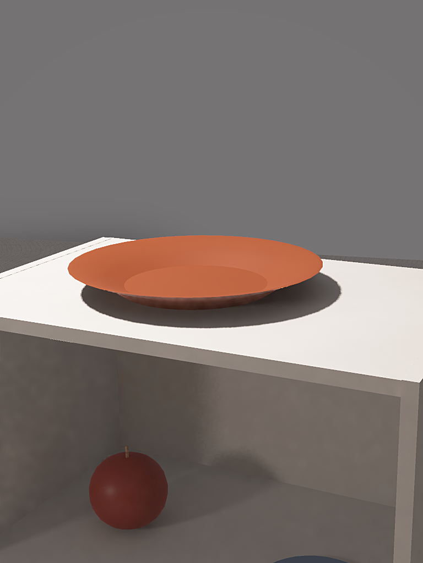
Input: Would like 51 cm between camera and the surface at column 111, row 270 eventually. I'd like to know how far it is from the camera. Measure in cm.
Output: 69
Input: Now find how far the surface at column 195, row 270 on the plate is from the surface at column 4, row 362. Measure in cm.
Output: 17
